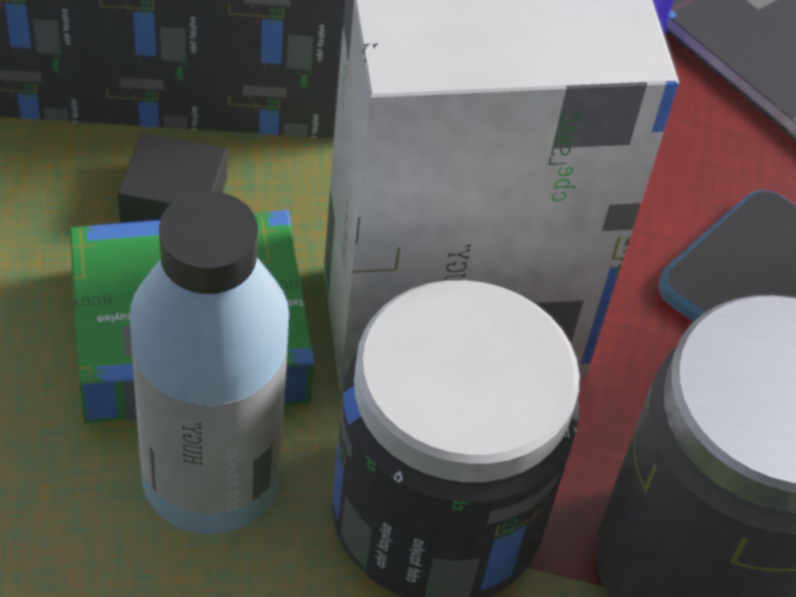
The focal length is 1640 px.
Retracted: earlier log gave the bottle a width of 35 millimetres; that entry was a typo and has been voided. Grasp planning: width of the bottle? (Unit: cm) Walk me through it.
Distance ≈ 52.8 cm
Edge pixels: (132, 359), (286, 365)
Apparent size = √((286 − 132)² + (365 − 359)²) = 154 px
Physical size = distance × apparent size / focal length = 52.8 × 154 / 1640 = 5.0 cm
